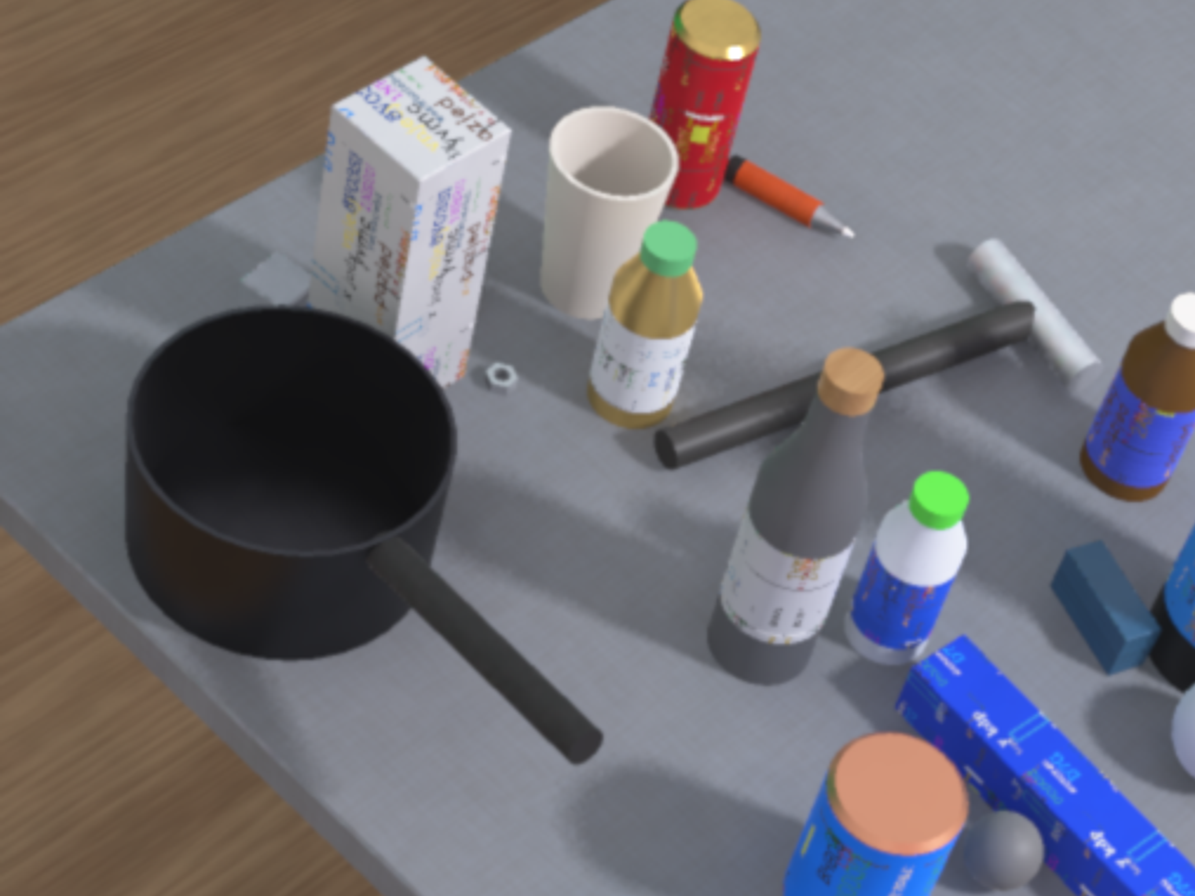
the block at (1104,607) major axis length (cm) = 8
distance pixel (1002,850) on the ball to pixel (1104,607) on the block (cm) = 19
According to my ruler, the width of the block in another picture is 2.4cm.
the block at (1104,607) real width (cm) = 4
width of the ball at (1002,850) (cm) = 4
